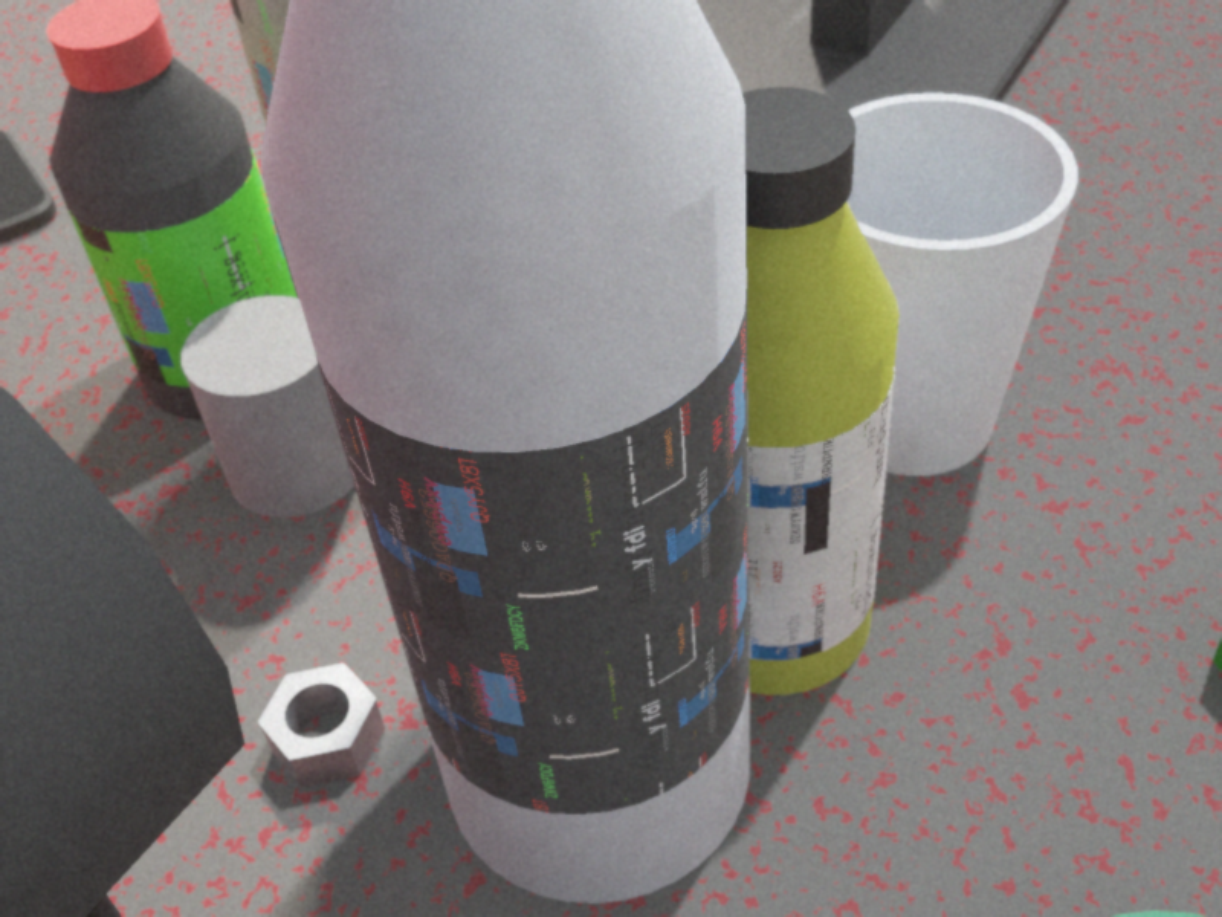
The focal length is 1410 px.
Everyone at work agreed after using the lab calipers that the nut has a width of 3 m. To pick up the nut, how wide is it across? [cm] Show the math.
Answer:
3 m can't be right, so I'll go by the picture.
Depth ≈ 35.3 cm
Edges: (266, 736), (378, 714)
Size in pixels = √((378 − 266)² + (736 − 714)²) = 114 px
True size = depth × size in pixels ÷ focal length = 35.3 × 114 ÷ 1410 = 2.9 cm
